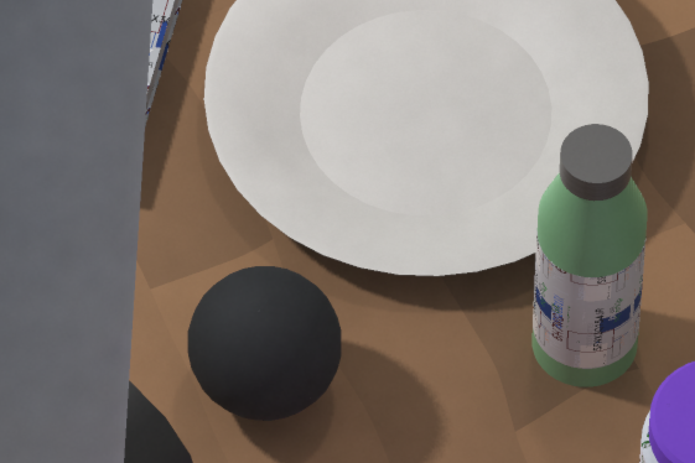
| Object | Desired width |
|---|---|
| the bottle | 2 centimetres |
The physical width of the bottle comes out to 4 centimetres.
